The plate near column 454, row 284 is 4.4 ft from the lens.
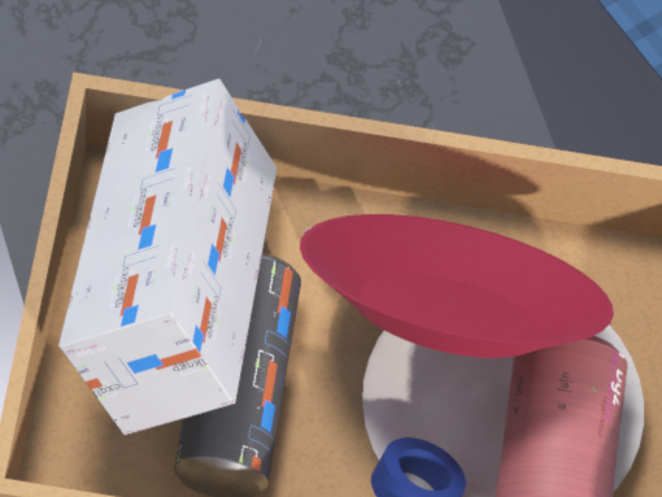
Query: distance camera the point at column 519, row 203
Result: 4.6 ft
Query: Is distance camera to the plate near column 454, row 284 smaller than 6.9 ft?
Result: yes
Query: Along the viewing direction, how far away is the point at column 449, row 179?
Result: 4.5 ft
